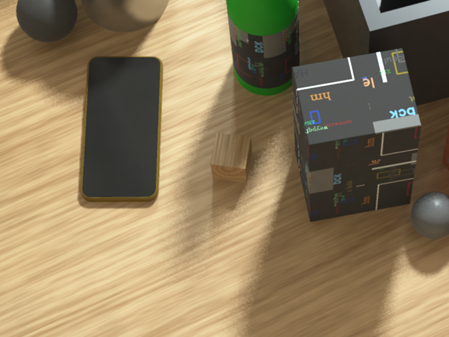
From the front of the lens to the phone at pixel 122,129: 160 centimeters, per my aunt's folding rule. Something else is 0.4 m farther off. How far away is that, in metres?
2
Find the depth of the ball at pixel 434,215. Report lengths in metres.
1.53
